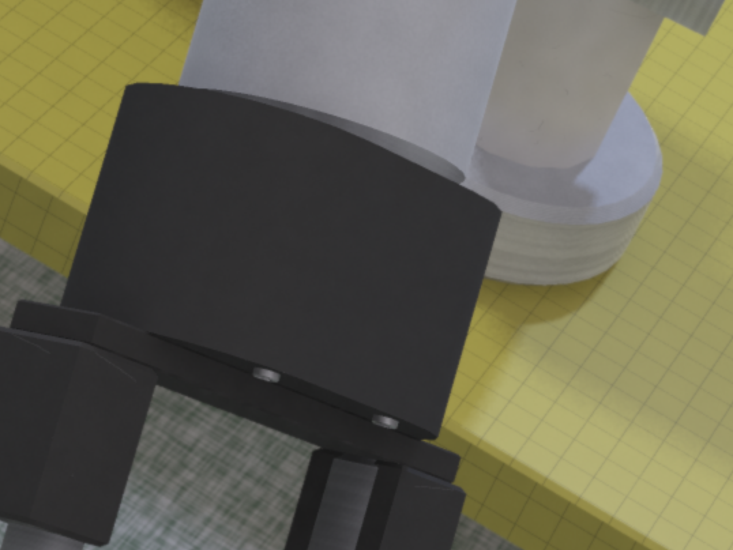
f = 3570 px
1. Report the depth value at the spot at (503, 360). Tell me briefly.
The range from the camera to the spot at (503, 360) is 116.3cm.
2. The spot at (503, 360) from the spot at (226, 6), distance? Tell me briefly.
A string stretched from the spot at (503, 360) to the spot at (226, 6) would measure 50.5cm.
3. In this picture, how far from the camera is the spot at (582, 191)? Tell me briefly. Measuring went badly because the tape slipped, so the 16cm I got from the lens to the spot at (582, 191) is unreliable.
In camera coordinates, the spot at (582, 191) has a depth of 118.9cm.
